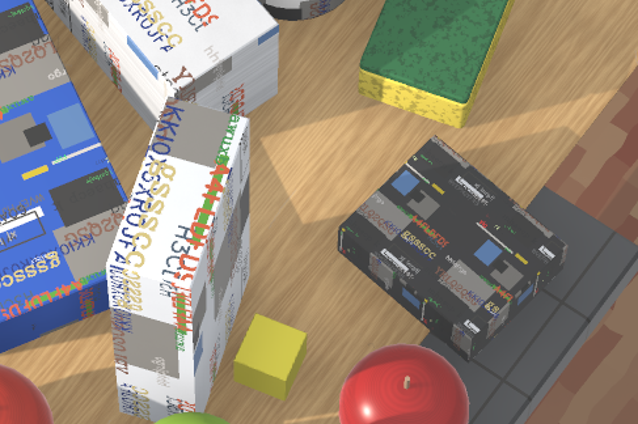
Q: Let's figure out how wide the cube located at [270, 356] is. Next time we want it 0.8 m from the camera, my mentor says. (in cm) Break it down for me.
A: Depth ≈ 156.6 cm
Opposite edges: (241, 345), (299, 368)
Apparent span = sqrt((299 - 241)^2 + (368 - 345)^2) = 62 px
Focal length ≈ 3190 px
True span = depth * apparent span / focal length = 156.6 * 62 / 3190 = 3.0 cm
